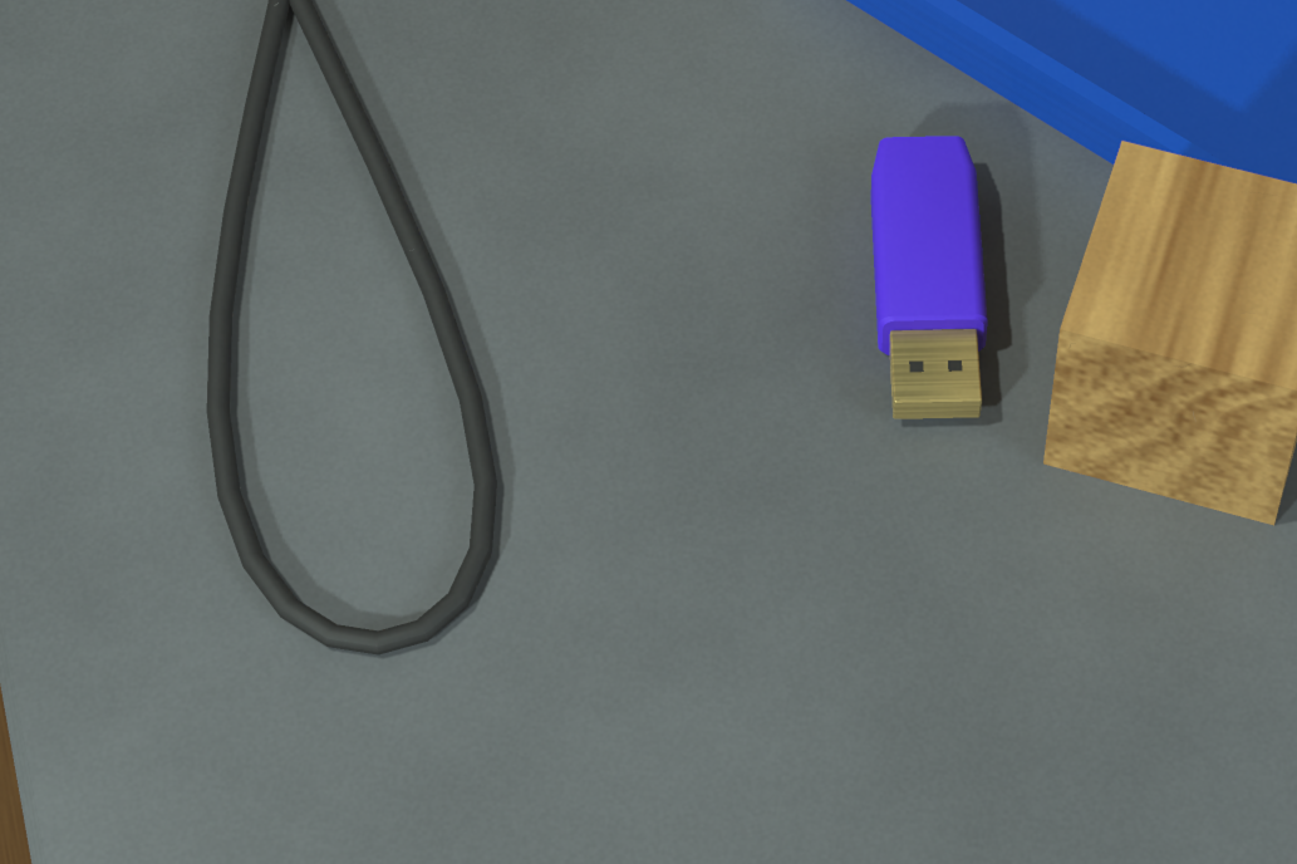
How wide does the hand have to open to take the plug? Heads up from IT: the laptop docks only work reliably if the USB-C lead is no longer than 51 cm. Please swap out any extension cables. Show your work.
Depth ≈ 43.4 cm
Edges: (876, 280), (983, 274)
Size in the image = √((983 − 876)² + (280 − 274)²) = 107 px
Focal length ≈ 3130 px
Real size = depth × size in the image / focal length = 43.4 × 107 / 3130 = 1.5 cm
